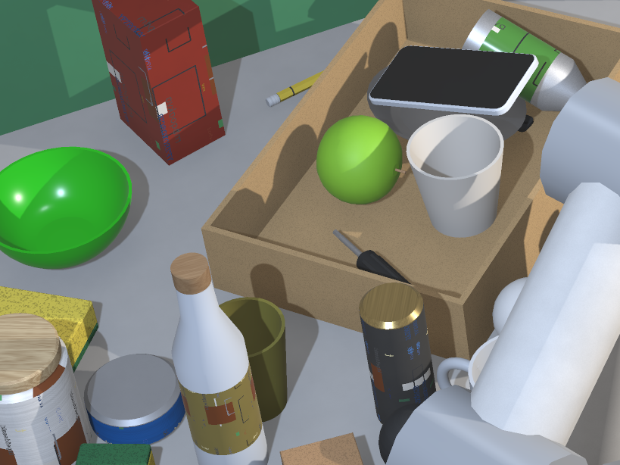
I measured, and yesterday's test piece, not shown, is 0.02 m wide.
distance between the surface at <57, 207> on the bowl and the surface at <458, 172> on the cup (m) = 0.38
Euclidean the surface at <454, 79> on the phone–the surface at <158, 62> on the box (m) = 0.27
